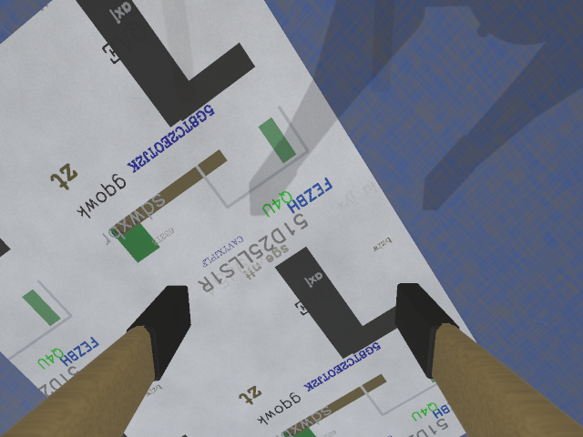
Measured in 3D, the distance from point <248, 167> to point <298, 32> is 6.2 cm.
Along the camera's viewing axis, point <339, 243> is 15.5 cm out.
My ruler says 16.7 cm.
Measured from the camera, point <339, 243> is 16.7 cm away.
